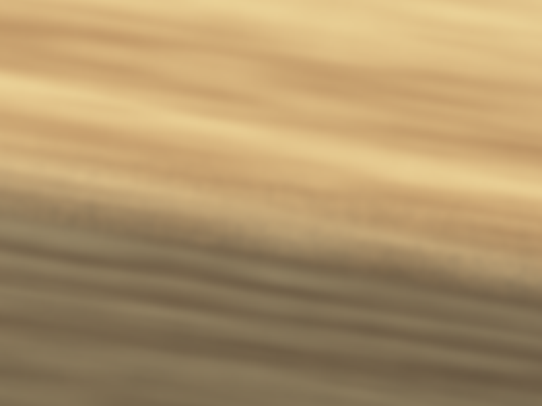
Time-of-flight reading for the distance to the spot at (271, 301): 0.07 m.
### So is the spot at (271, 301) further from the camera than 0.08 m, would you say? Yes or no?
no

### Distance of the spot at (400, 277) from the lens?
0.07 m

